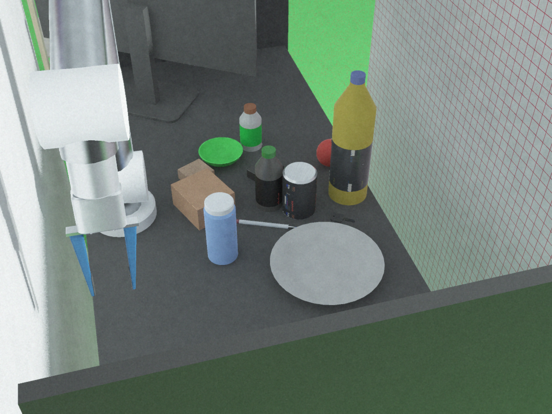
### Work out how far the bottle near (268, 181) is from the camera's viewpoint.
1449mm

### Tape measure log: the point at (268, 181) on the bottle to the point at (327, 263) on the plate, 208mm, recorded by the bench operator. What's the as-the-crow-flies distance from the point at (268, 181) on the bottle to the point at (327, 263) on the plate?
208mm

